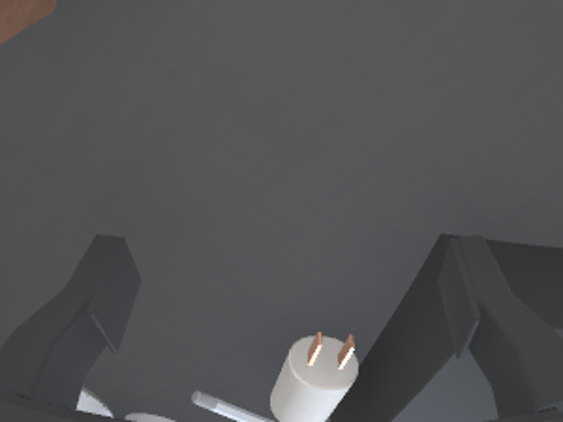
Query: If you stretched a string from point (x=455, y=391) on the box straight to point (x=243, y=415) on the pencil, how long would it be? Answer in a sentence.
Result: In the real scene, point (x=455, y=391) on the box and point (x=243, y=415) on the pencil are separated by 13.4 cm, point to point.
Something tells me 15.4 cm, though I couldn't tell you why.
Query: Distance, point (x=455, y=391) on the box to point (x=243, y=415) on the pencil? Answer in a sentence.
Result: Taking depth into account, point (x=455, y=391) on the box and point (x=243, y=415) on the pencil are 13.4 cm apart.
